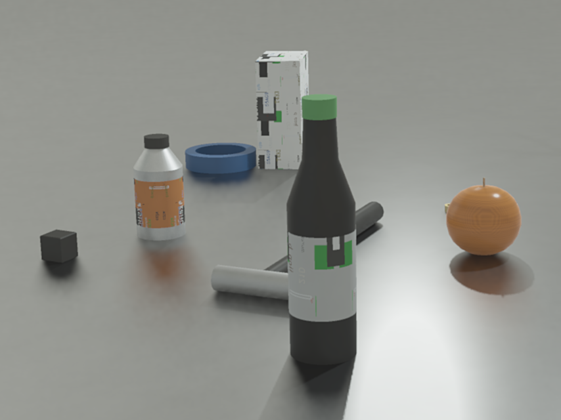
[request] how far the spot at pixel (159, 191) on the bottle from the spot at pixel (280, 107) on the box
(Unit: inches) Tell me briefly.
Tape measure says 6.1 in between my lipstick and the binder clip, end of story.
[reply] Approximately 15.3 in.
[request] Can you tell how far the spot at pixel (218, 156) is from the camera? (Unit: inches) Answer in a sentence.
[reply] The spot at pixel (218, 156) sits about 71.3 in away.
